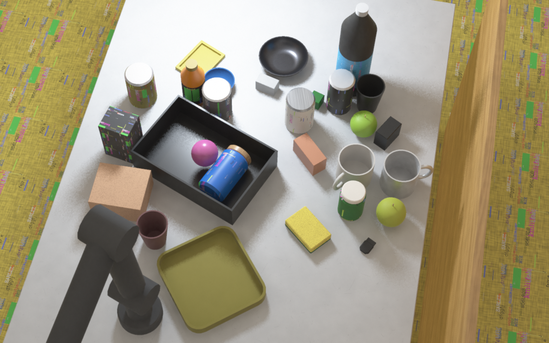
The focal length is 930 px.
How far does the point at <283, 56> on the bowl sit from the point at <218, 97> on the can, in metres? 0.29 meters.
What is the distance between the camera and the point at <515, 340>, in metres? 2.83 meters.
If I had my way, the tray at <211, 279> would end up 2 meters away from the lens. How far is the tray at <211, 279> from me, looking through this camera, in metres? 2.2 meters.
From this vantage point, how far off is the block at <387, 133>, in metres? 2.34 meters.
